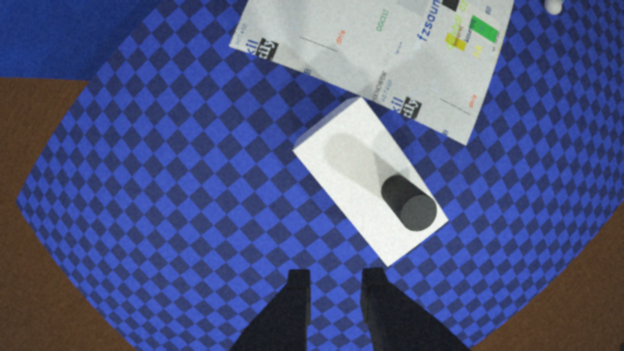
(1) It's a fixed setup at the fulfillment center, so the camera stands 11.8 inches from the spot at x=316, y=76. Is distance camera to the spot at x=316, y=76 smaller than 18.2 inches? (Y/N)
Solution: Y
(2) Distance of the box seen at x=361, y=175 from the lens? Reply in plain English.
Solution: It's 9.1 inches away.
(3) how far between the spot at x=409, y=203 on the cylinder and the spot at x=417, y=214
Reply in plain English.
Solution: 0.4 inches
